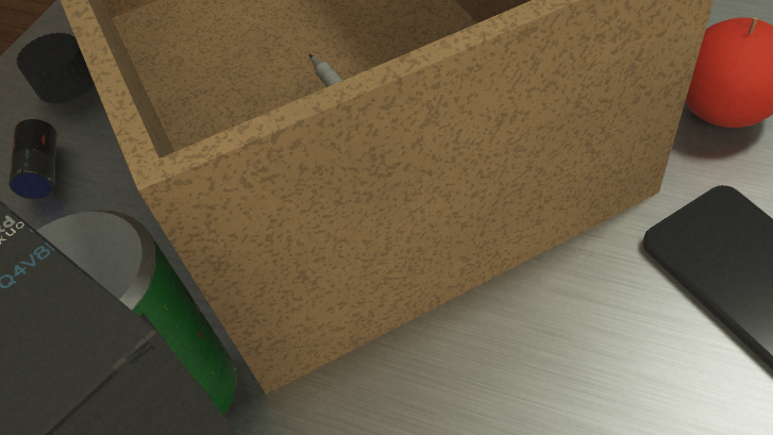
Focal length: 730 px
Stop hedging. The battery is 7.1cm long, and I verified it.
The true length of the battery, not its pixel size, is 7.1cm.
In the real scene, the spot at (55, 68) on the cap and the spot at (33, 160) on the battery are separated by 10.7cm, point to point.
